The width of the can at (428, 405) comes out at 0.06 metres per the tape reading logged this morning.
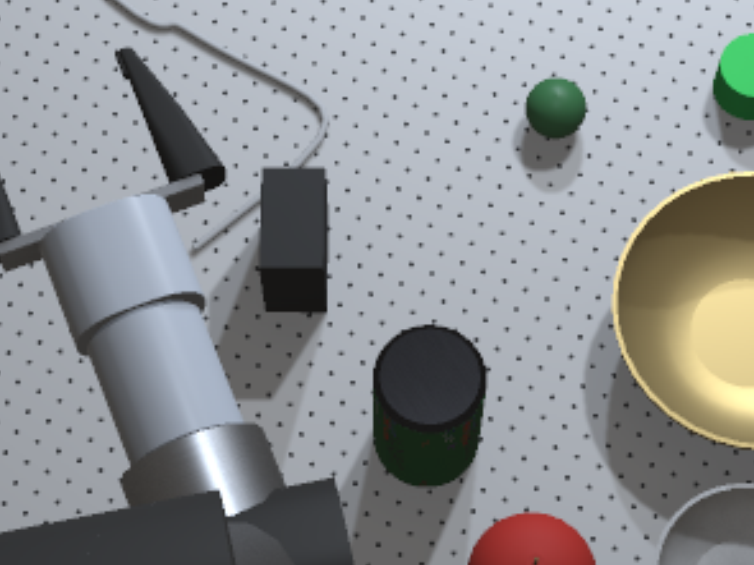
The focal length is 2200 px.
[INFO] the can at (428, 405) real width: 0.06 metres
